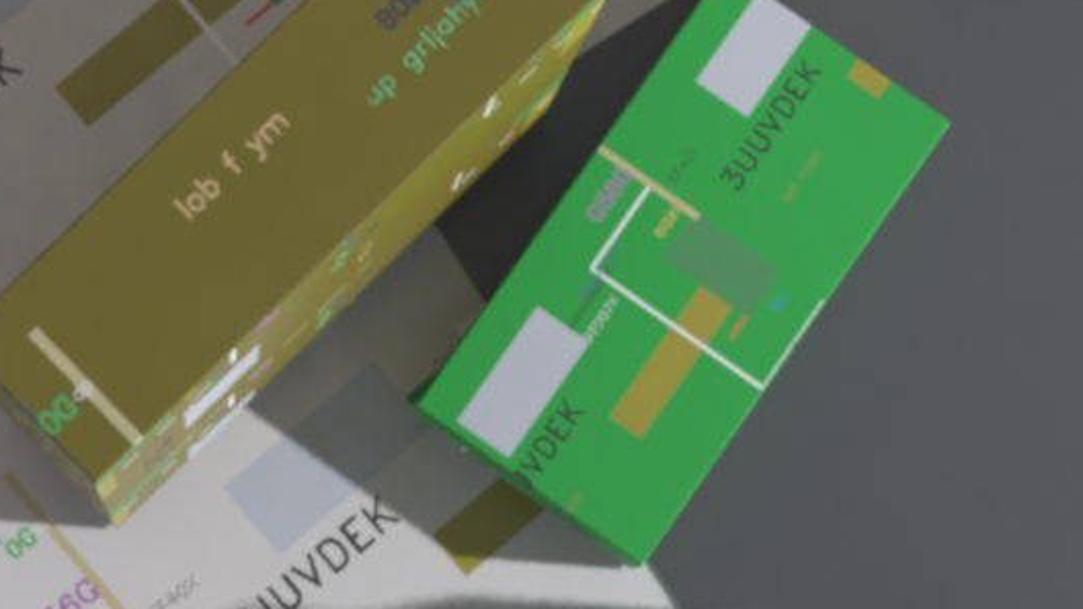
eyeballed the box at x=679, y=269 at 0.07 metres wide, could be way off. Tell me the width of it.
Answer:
0.09 metres
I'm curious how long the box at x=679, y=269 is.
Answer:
0.18 metres
